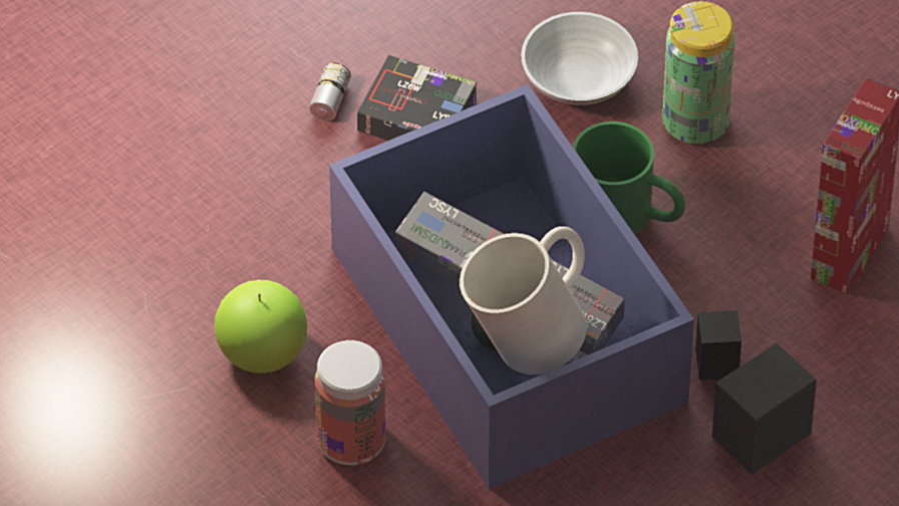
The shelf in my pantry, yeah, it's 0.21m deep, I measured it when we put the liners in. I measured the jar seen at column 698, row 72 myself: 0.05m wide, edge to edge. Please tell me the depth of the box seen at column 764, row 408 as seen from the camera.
3.54m.
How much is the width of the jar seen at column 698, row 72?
0.05m.
